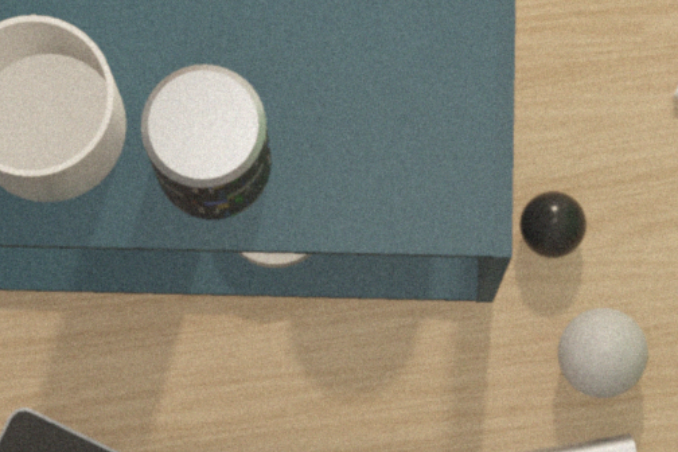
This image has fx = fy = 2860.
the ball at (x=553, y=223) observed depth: 180cm
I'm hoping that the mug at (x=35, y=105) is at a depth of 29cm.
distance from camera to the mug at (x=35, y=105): 163cm
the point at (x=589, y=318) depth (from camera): 178cm
